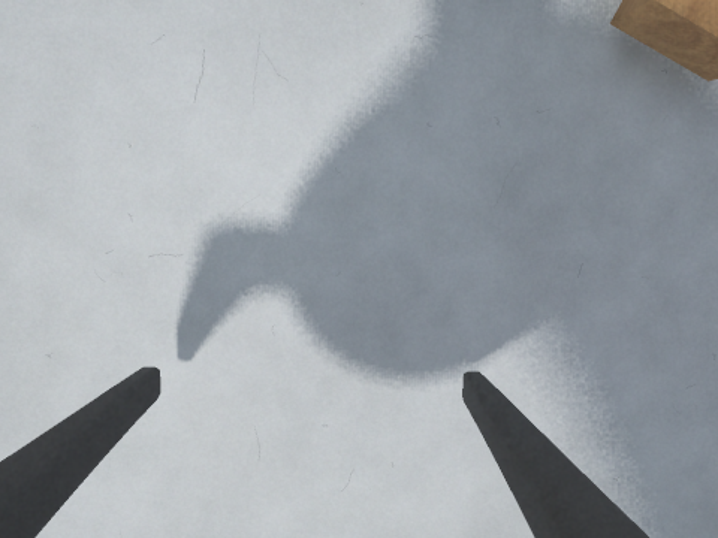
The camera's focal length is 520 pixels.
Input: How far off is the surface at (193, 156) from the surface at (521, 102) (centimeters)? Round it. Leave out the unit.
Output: 10
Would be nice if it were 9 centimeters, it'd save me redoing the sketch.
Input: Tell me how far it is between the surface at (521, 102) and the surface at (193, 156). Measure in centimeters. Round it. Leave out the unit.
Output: 10
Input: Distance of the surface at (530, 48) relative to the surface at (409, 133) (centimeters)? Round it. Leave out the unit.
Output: 4
